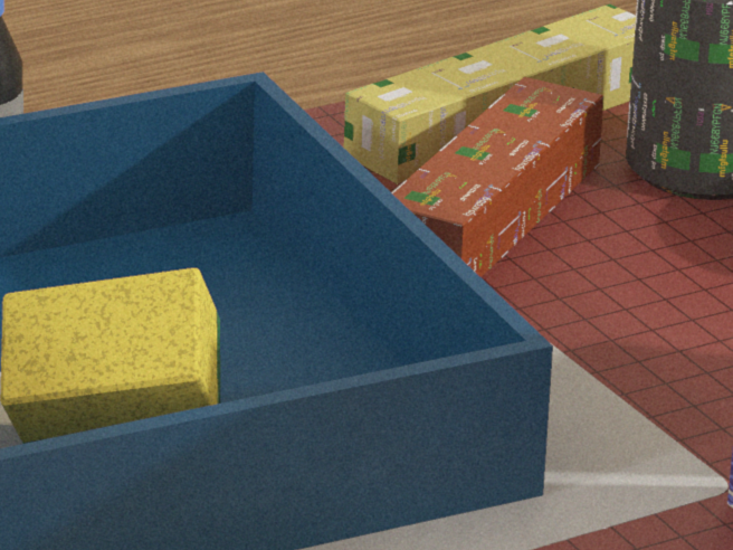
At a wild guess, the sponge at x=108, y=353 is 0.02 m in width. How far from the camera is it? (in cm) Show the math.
Physical size ≈ 6.2 cm
Opposite edges: (99, 281), (118, 423)
Size in pixels = √((118 - 99)² + (423 - 281)²) = 143 px
Focal length ≈ 3620 px
Depth = focal length × physical size / size in pixels = 3620 × 6.2 / 143 = 157.0 cm
